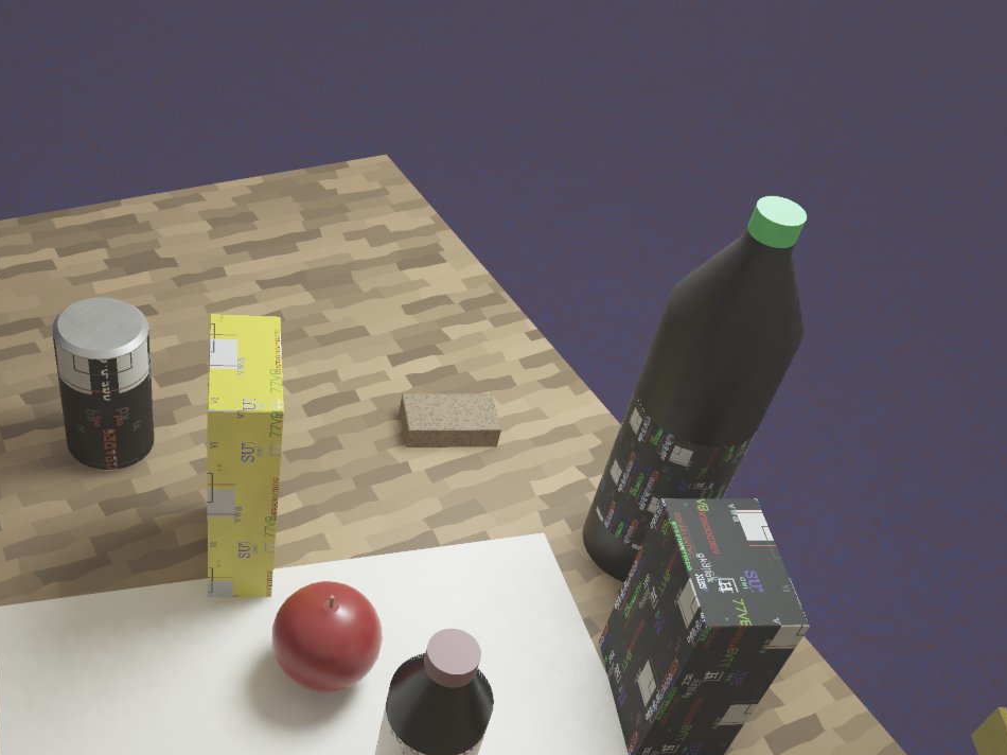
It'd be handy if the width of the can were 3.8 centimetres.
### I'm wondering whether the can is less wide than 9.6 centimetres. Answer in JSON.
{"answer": true}

